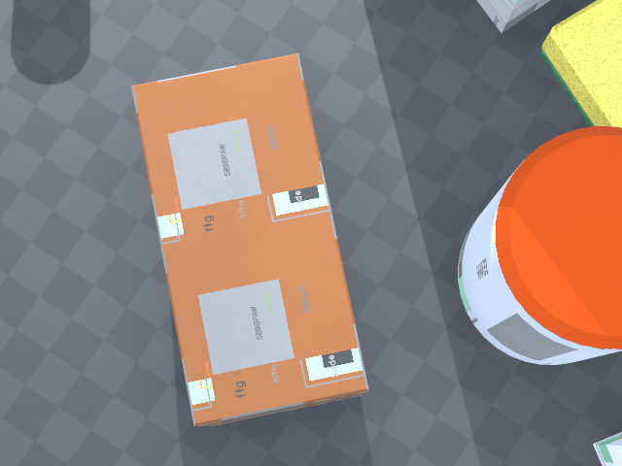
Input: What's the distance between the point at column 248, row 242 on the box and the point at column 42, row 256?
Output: Approximately 12.1 cm.
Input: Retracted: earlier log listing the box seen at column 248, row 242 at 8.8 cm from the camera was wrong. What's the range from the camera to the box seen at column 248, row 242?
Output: Approximately 40.7 cm.
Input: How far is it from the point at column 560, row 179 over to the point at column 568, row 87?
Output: Approximately 12.4 cm.
